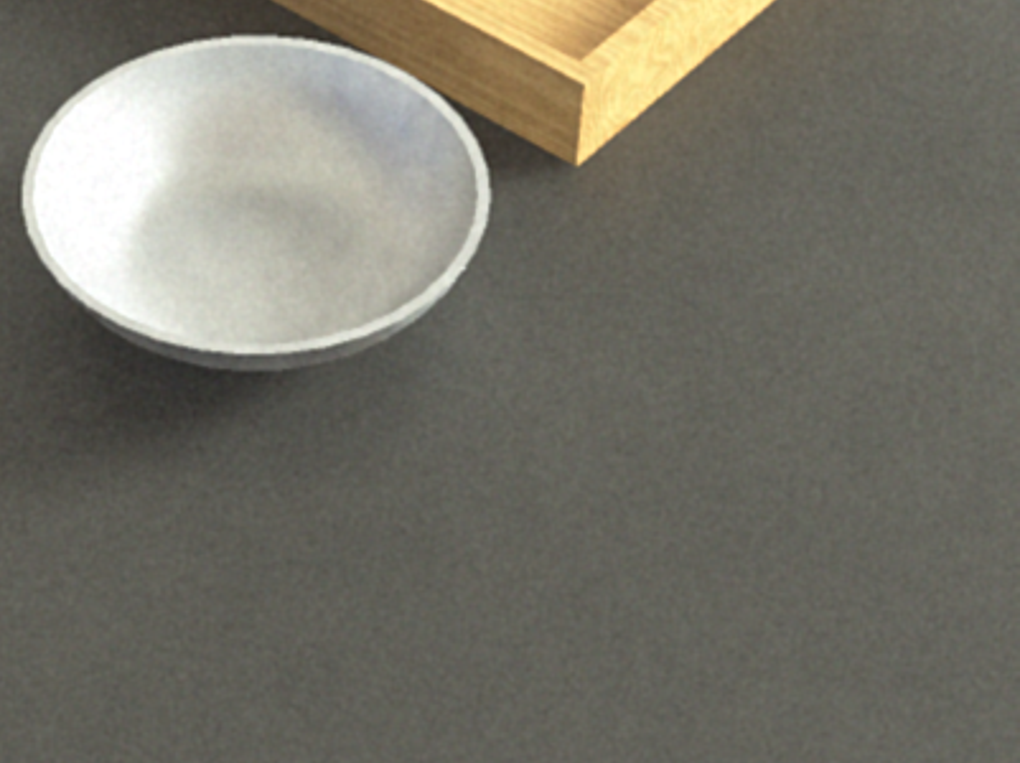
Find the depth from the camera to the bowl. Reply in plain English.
Maybe 80.4 centimetres.
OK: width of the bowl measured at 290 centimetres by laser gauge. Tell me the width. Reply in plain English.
That 290 centimetres doesn't fit this picture. I'd estimate 11.7 centimetres.
